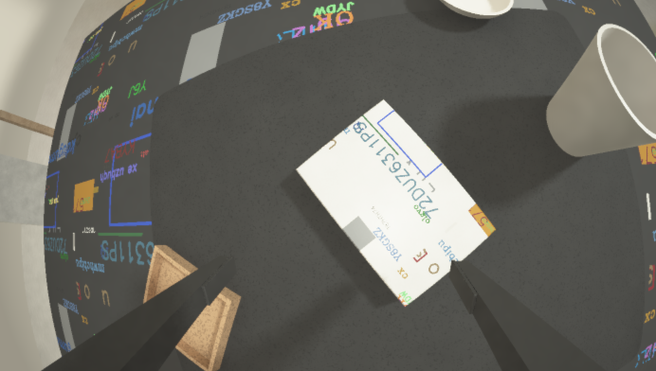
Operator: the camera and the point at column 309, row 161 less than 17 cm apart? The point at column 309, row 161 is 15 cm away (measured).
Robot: Yes
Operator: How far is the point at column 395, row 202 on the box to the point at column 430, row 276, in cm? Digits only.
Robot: 4
